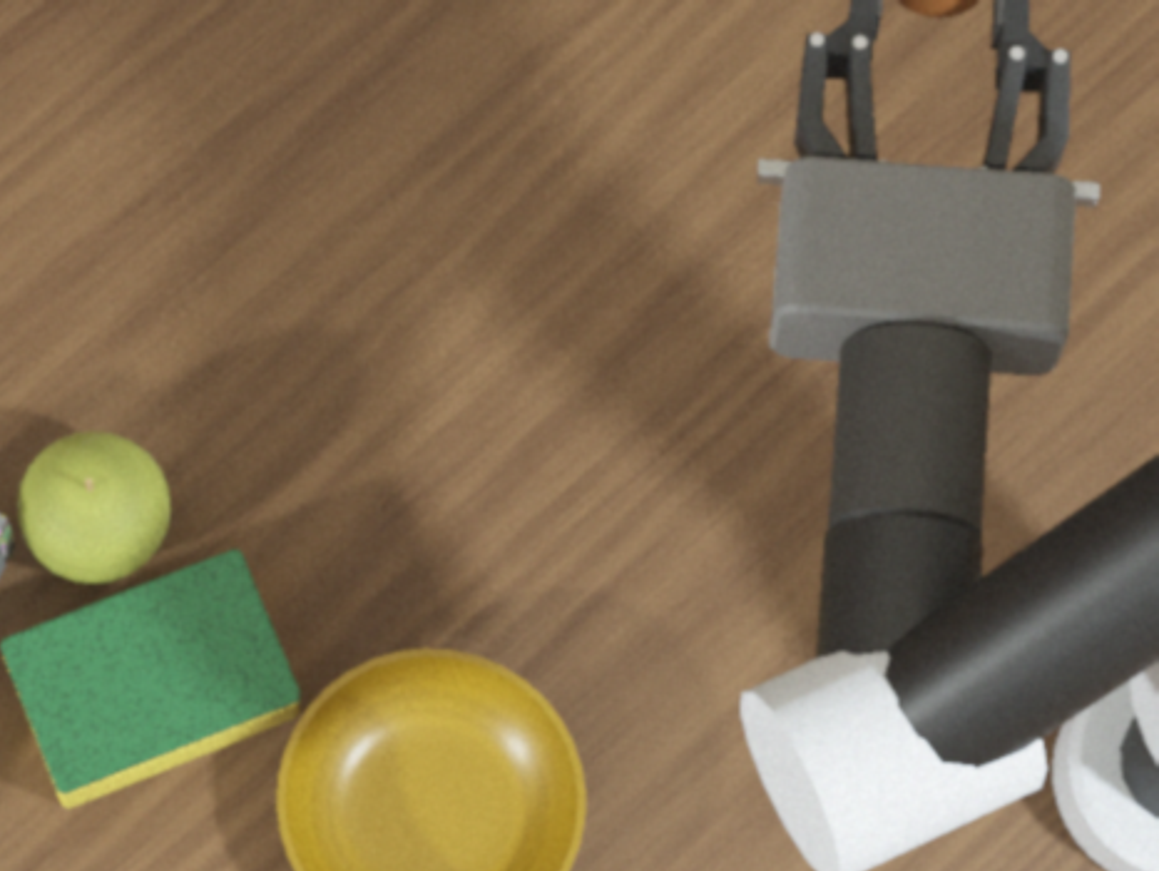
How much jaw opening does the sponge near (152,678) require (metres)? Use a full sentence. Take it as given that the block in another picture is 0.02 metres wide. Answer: The span of the sponge near (152,678) from edge to edge is 0.07 metres.
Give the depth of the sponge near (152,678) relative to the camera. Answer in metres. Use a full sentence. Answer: The distance between the lens and the sponge near (152,678) is 1.31 metres.
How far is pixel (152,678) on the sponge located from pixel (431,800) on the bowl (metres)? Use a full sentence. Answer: In the real scene, pixel (152,678) on the sponge and pixel (431,800) on the bowl are separated by 0.12 metres, point to point.
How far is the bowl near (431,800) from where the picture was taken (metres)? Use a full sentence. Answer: In camera coordinates, the bowl near (431,800) has a depth of 1.33 metres.
